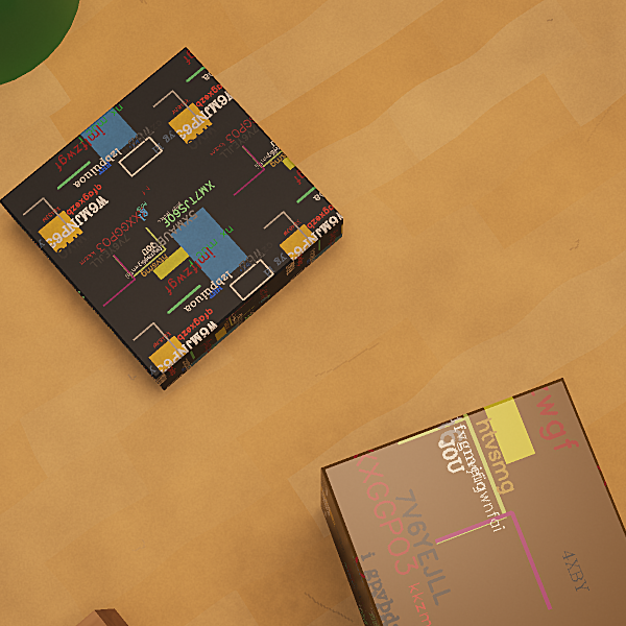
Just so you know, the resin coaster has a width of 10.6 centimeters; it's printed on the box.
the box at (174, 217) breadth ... 8.6 centimeters
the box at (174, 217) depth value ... 49.2 centimeters
